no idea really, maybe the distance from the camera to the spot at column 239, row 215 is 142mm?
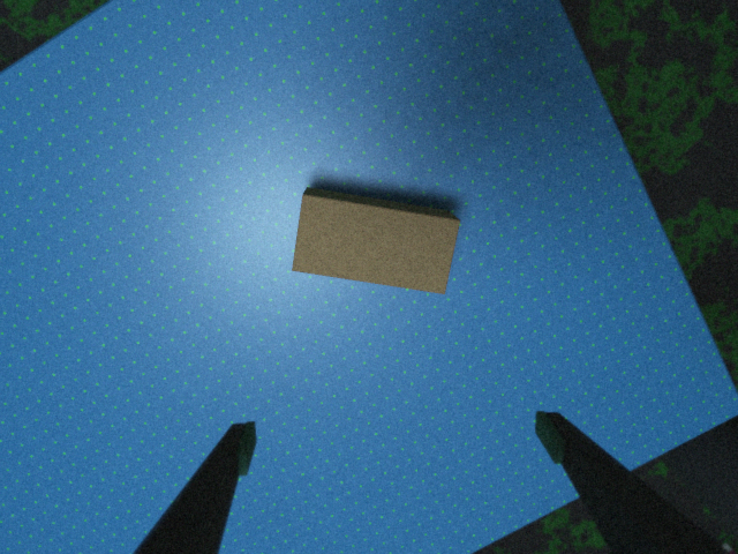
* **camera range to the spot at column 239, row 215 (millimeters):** 416
